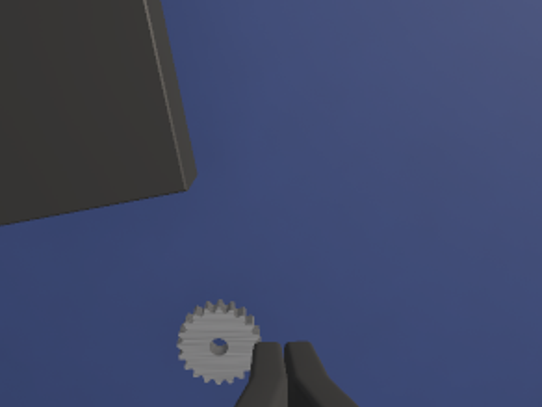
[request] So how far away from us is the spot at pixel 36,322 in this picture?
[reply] 26.5 cm.
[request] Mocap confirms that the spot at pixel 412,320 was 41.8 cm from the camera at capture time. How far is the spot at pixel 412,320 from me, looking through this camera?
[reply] From what you told me, 41.8 cm.
